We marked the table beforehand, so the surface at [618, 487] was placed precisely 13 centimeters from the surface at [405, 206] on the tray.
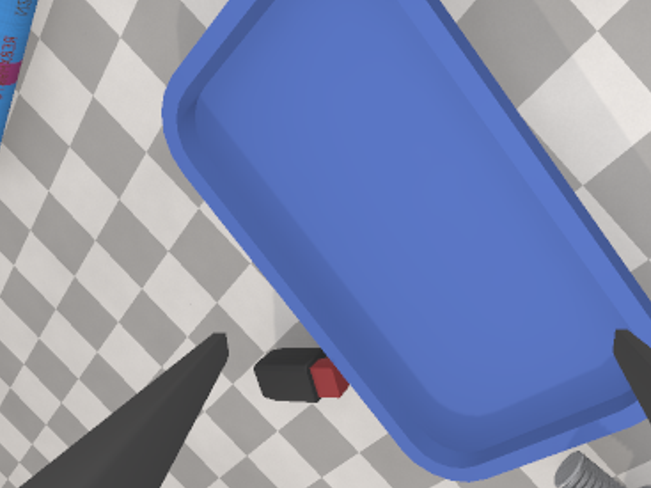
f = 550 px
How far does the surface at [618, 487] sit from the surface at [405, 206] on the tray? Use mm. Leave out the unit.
130
